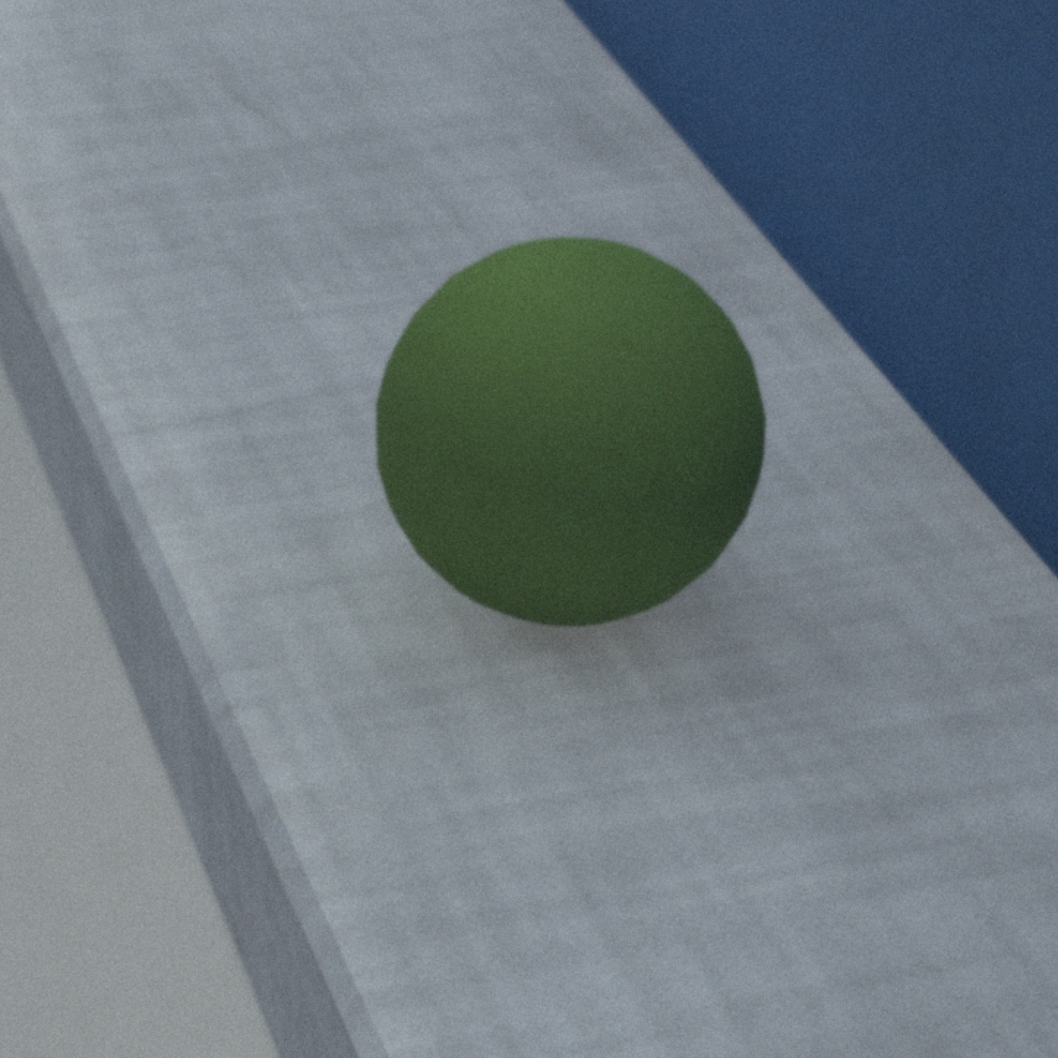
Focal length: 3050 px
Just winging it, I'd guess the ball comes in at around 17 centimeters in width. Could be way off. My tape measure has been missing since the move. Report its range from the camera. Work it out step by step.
Actual span ≈ 4.1 cm
Edge pixels: (376, 431), (764, 431)
Apparent span = 764 − 376 = 388 px
Depth = focal length × actual span / apparent span = 3050 × 4.1 / 388 = 32.2 cm
